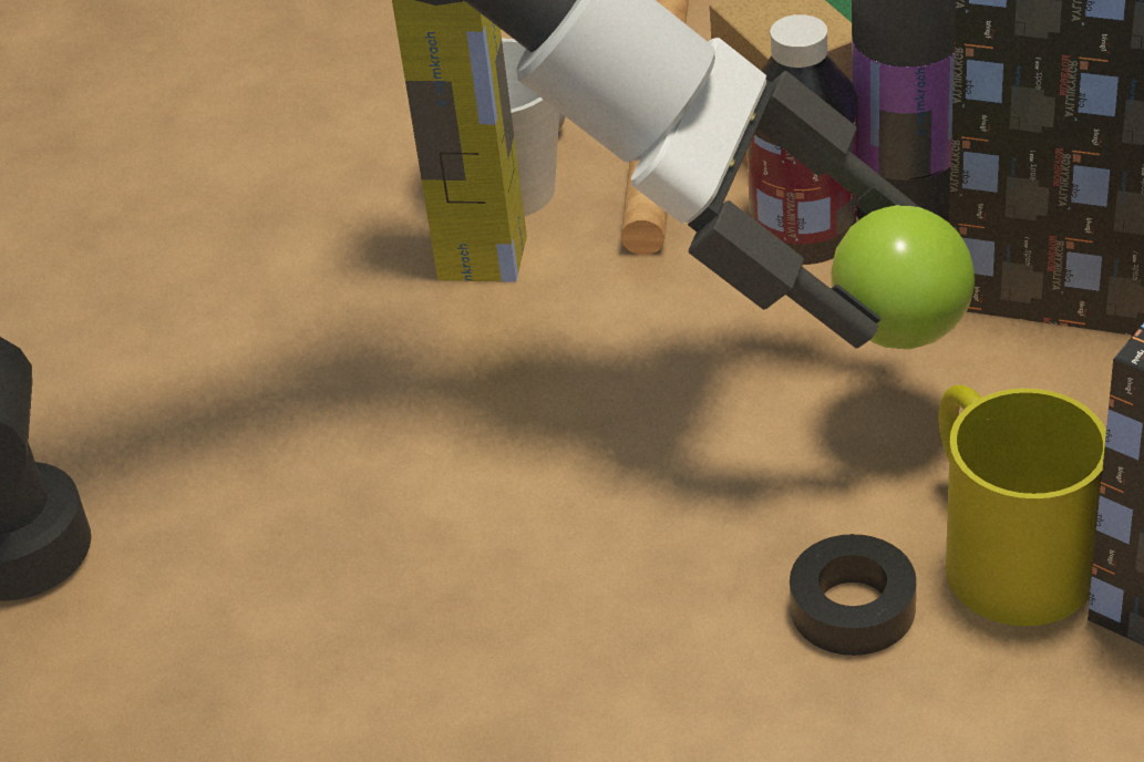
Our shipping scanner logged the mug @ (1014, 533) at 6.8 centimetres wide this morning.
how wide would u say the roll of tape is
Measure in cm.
5.8 cm
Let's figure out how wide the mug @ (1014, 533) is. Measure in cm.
6.8 cm
